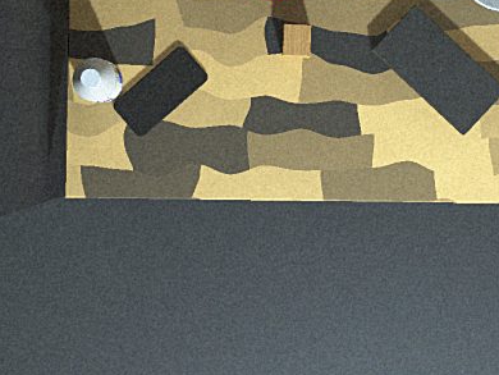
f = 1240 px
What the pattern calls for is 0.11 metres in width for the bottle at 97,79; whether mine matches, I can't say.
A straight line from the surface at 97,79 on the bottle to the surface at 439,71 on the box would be 0.56 metres long.
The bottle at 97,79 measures 0.08 metres across.
